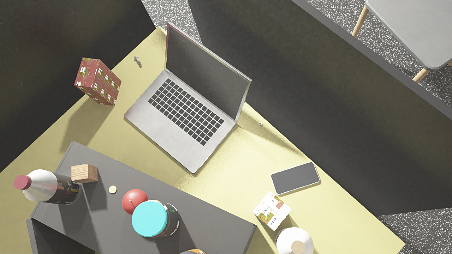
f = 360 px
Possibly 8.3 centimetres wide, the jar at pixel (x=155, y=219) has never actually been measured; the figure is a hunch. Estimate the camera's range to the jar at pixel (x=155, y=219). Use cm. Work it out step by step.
True span: about 7.6 cm
Edges: (155, 200), (155, 237)
Apparent span = 237 - 200 = 37 px
Depth = focal length * true span / apparent span = 360 * 7.6 / 37 = 73.9 cm
